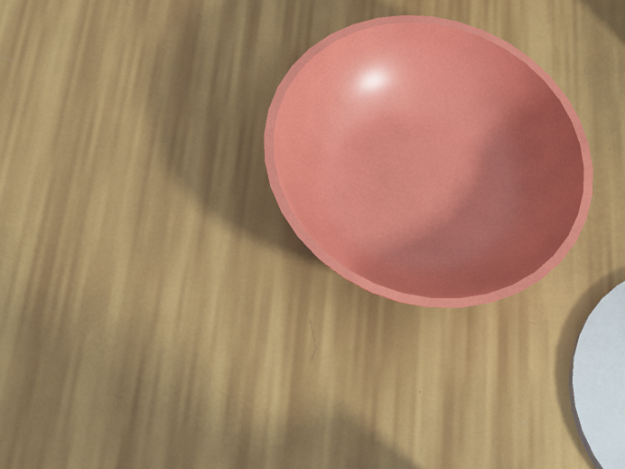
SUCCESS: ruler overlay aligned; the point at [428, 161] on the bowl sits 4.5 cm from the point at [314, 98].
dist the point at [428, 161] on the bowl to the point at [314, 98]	4.5 cm.
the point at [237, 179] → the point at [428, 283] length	7.4 cm.
